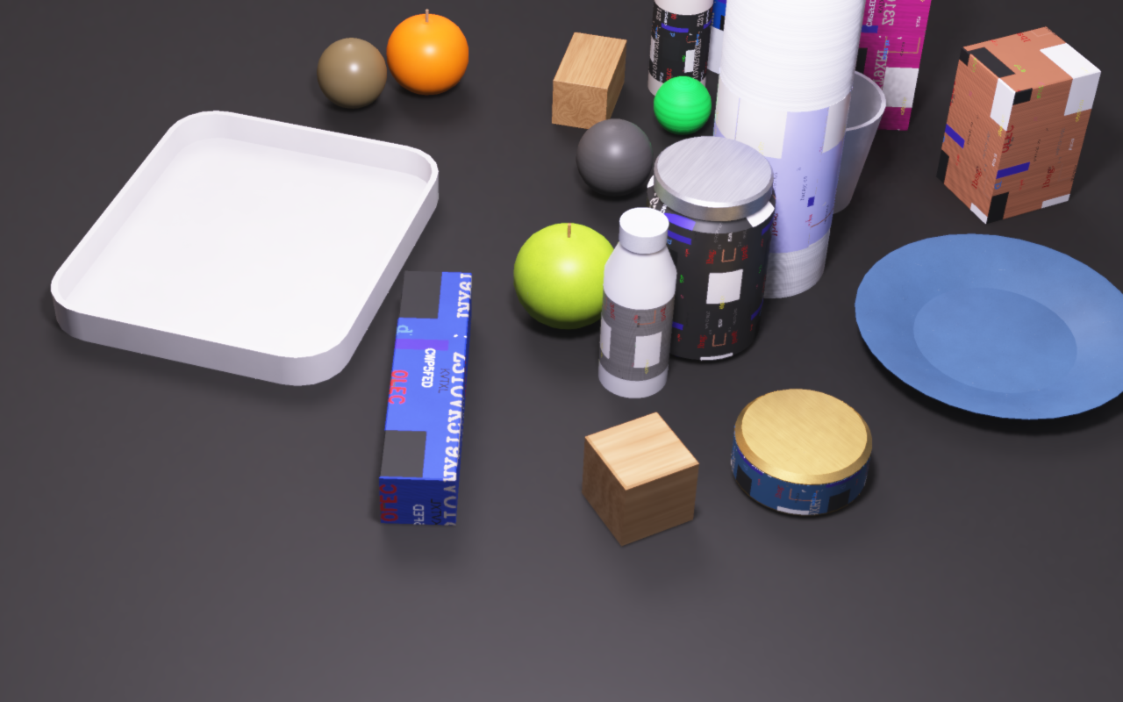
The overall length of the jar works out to 0.147 m.
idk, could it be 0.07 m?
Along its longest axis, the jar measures 0.147 m.
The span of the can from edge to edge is 0.083 m.
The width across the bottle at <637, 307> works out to 0.044 m.
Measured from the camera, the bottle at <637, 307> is 1.196 m away.
